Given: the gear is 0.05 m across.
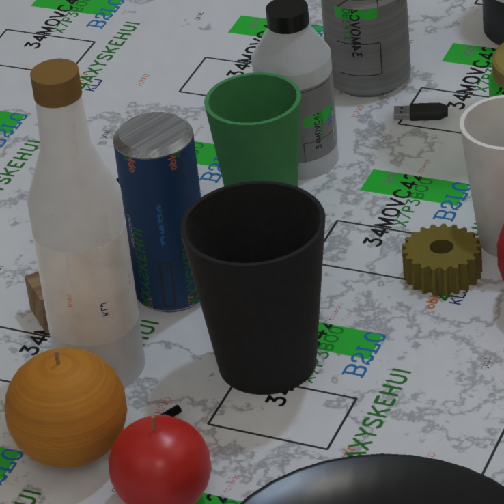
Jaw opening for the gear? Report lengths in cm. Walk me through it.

Real size = 5.0 cm (your figure)
There's nothing to calculate: the width is 5.0 cm.
